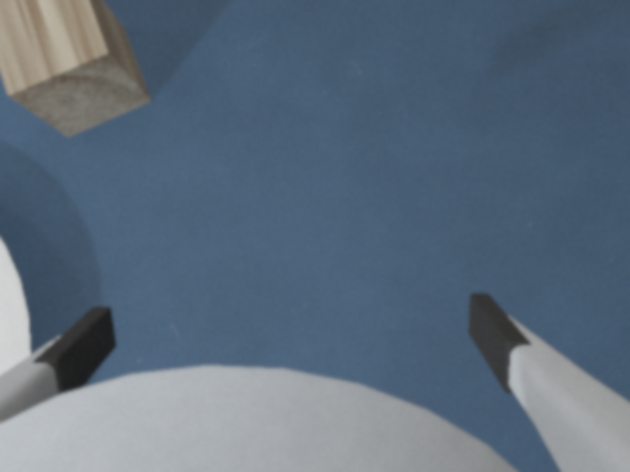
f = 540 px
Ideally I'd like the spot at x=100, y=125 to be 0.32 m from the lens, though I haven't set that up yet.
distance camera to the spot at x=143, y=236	0.271 m.
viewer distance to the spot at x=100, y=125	0.286 m.
